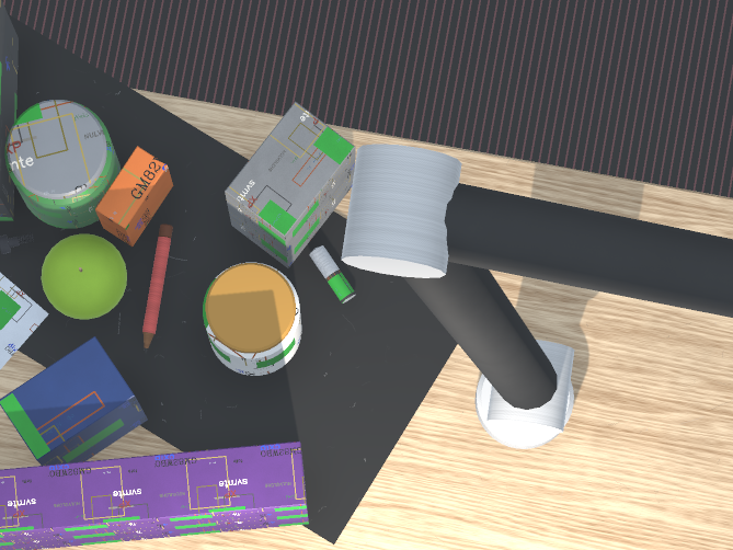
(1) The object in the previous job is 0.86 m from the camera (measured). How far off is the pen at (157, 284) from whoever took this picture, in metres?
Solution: 2.72 m.
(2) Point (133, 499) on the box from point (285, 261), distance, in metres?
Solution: 0.29 m.
